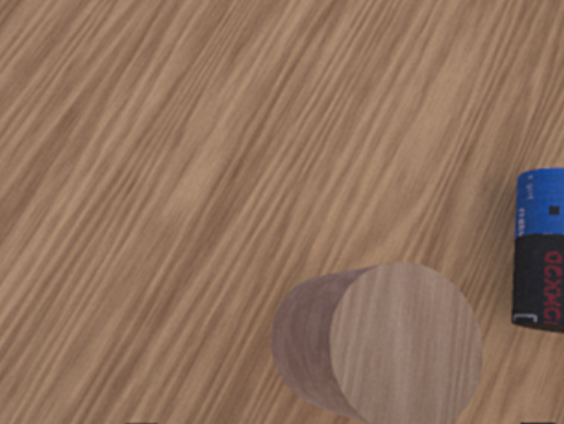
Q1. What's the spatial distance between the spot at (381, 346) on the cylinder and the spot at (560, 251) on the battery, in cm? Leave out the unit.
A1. 8.2

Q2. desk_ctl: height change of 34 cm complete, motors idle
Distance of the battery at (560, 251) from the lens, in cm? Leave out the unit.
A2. 20.3

